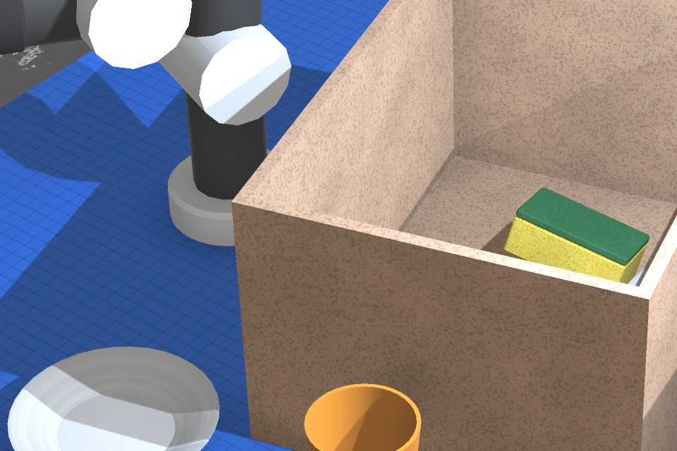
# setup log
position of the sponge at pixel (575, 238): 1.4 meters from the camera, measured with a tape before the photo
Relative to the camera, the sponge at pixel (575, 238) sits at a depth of 1.4 meters.
